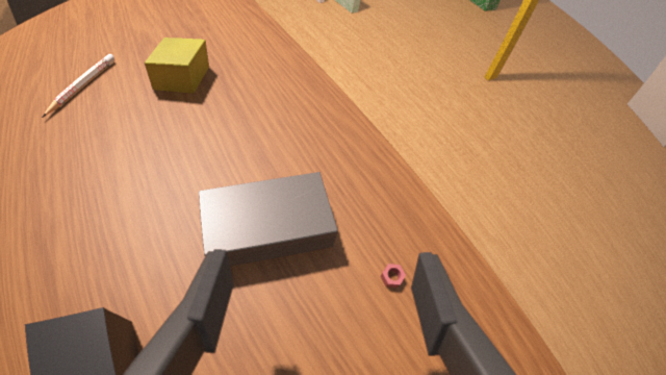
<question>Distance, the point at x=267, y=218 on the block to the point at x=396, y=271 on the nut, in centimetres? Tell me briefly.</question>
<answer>roughly 8.5 centimeters</answer>
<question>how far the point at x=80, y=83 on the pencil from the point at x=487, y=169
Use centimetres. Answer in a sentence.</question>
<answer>They're about 148 centimeters apart.</answer>
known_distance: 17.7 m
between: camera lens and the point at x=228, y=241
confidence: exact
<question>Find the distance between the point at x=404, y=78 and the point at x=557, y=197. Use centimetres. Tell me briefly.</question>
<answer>Roughly 98 centimeters.</answer>
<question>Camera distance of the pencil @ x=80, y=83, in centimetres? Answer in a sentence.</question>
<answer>It's 25.2 centimeters away.</answer>
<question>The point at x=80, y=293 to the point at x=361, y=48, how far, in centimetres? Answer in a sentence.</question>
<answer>They're about 182.7 centimeters apart.</answer>
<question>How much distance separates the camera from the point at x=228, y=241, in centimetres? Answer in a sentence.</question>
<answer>17.7 m can't be right. It looks like about 17.7 centimeters.</answer>
